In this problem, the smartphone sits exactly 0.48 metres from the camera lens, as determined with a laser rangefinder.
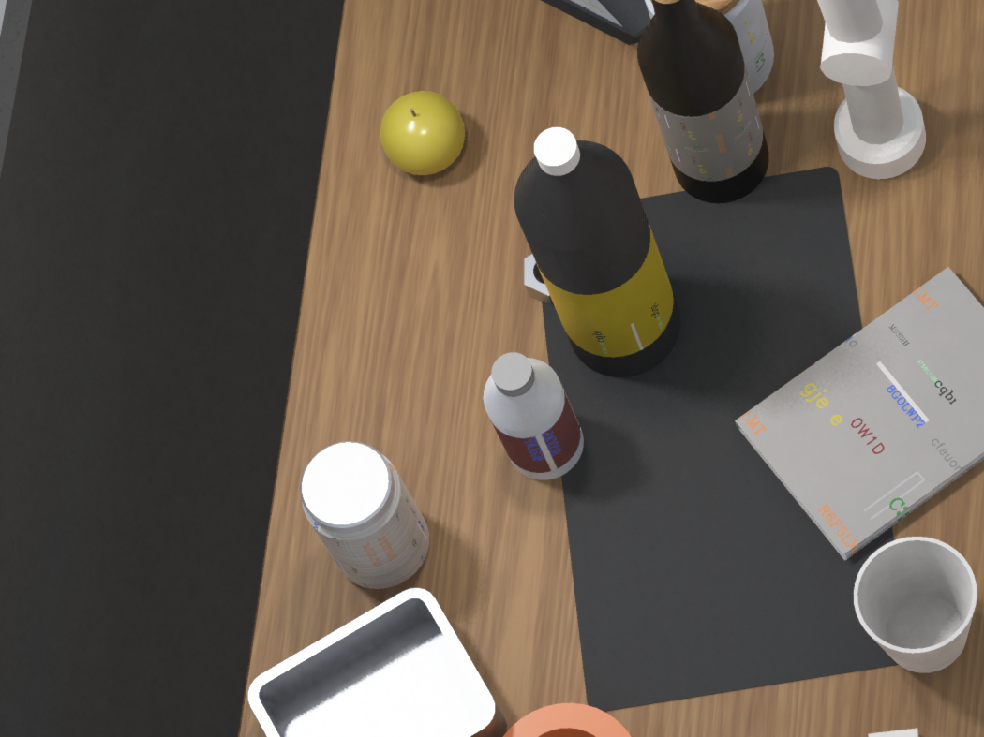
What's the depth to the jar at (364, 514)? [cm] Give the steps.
Actual size: about 7.2 cm
Opposite edges: (323, 541), (405, 488)
Size in the image = sqrt((405 - 323)^2 + (541 - 488)^2) = 98 px
Focal length: about 3840 px
Depth = focal length * actual size / size in the image = 3840 * 7.2 / 98 = 282.1 cm
